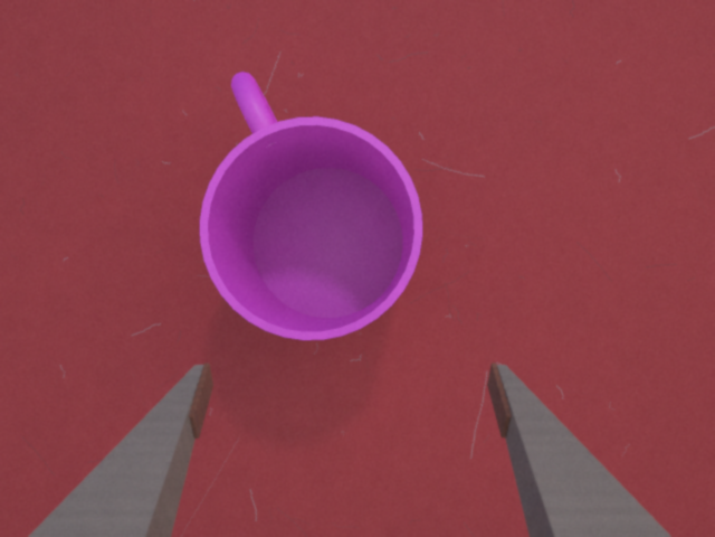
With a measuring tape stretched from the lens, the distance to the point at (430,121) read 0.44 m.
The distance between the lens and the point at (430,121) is 0.44 m.
